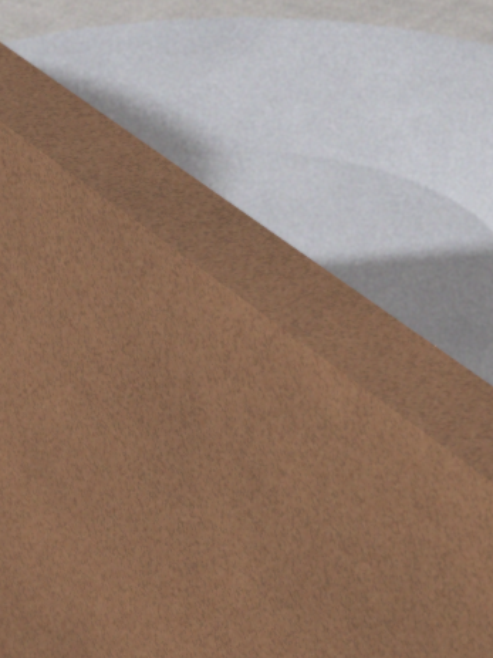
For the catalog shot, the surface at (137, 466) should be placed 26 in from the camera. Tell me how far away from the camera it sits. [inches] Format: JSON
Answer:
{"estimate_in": 20.5}
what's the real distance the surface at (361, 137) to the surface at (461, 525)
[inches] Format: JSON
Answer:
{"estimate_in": 17.9}
